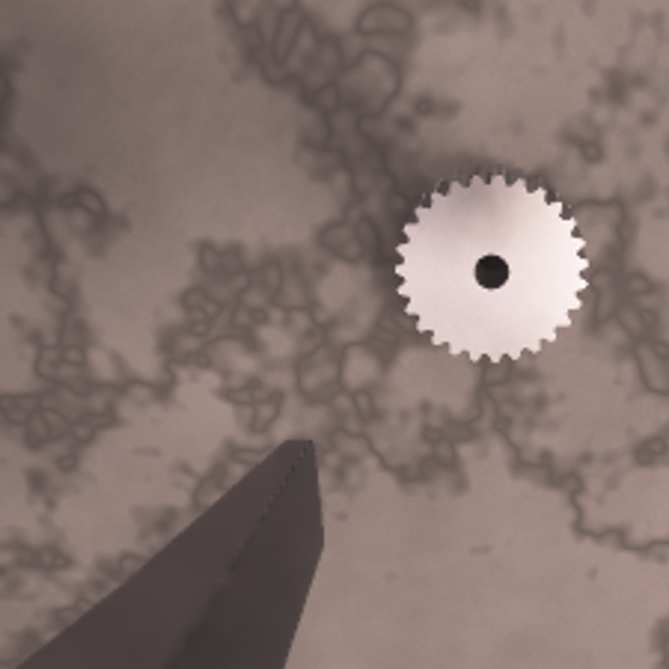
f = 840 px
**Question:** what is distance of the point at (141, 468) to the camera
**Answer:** 28.2 cm

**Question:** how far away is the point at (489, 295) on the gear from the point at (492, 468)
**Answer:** 6.6 cm

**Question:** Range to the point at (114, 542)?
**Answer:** 29.3 cm

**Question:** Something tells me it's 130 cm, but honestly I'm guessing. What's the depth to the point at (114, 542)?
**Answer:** 29.3 cm

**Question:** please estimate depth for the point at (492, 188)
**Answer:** 21.1 cm

